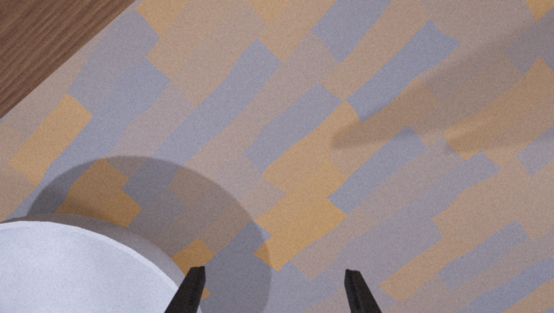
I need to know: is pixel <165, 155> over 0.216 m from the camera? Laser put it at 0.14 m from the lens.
no

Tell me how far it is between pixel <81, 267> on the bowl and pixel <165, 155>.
0.071 m

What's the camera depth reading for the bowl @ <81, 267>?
0.156 m from the camera.

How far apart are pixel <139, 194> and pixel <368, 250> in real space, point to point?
I get 0.107 m.

